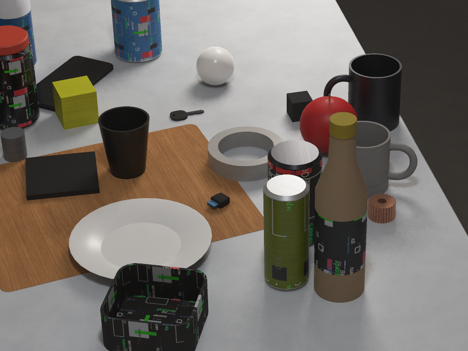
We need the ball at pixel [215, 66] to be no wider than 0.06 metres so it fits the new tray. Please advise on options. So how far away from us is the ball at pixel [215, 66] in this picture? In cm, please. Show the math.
Actual size ~ 5.6 cm
Edges: (196, 65), (234, 65)
Size in pixels = 234 - 196 = 38 px
Focal length ~ 1310 px
Depth = focal length * actual size / size in pixels = 1310 * 5.6 / 38 = 193.1 cm
